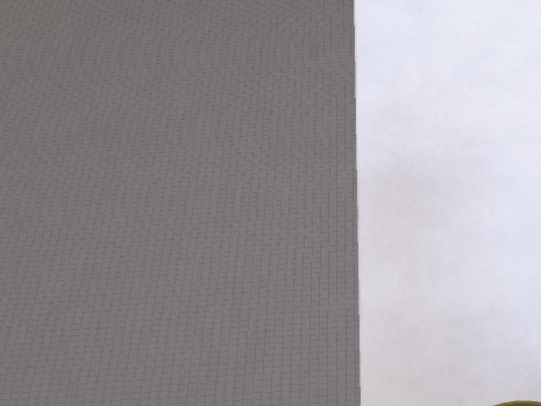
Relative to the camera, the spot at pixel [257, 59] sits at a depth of 113 inches.
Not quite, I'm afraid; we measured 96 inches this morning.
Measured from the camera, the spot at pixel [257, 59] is 96 inches away.
